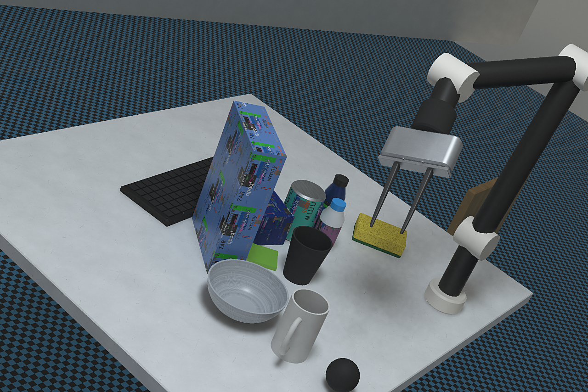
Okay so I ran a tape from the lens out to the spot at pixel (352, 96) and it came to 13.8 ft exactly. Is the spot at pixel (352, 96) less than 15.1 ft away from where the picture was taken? Yes
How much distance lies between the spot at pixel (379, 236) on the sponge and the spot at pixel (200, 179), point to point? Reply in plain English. A string stretched from the spot at pixel (379, 236) on the sponge to the spot at pixel (200, 179) would measure 1.1 ft.
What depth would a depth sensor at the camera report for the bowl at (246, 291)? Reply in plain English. The camera is separated from the bowl at (246, 291) by 4.7 ft.
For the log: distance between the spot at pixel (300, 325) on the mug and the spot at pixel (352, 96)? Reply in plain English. As the crow flies, the spot at pixel (300, 325) on the mug to the spot at pixel (352, 96) is 9.8 ft.
